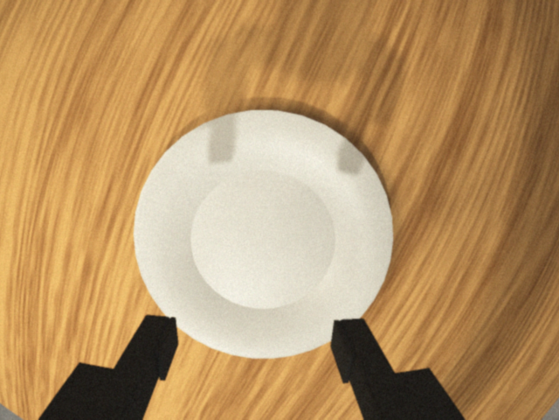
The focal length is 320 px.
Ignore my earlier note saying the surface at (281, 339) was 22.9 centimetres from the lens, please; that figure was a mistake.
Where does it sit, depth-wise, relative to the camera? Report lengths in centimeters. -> 22.8
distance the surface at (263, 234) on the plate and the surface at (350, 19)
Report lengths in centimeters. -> 16.1
